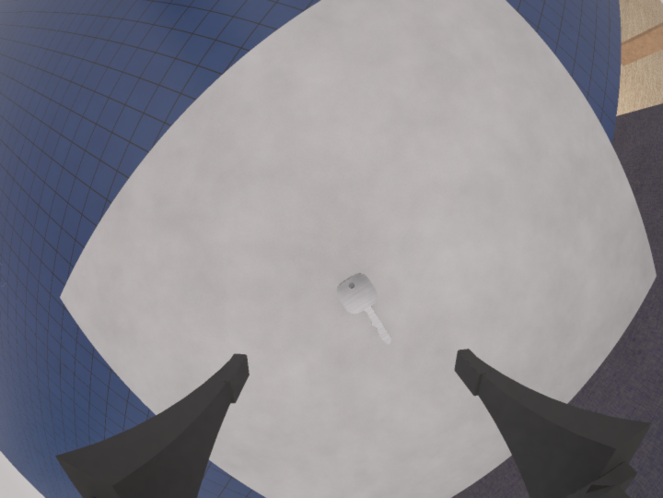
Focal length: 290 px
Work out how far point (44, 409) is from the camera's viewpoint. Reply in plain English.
Roughly 21.3 cm from the viewpoint.

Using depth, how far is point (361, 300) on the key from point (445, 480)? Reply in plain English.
I get 23 cm.

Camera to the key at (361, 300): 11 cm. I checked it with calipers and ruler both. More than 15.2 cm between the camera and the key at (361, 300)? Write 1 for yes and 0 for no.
0

